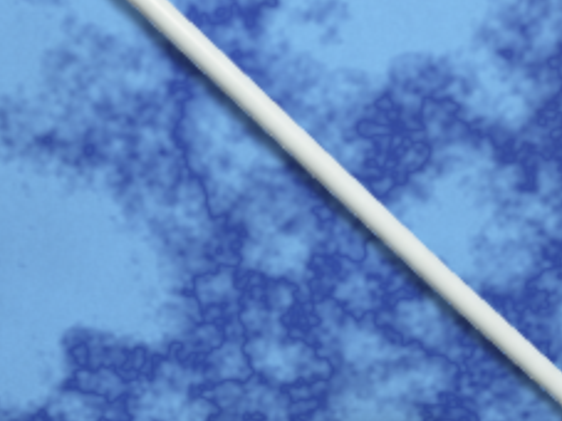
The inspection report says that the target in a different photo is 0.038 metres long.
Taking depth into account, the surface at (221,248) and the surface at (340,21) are 0.043 metres apart.
